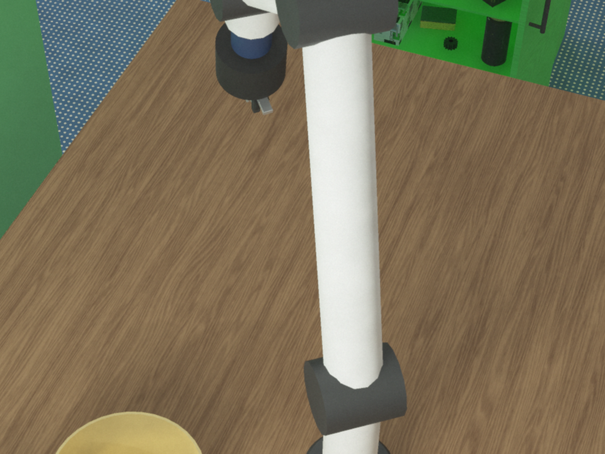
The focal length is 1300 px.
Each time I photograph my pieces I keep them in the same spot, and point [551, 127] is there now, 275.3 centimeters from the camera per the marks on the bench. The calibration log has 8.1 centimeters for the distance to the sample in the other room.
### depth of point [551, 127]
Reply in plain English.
It's 275.3 centimeters.

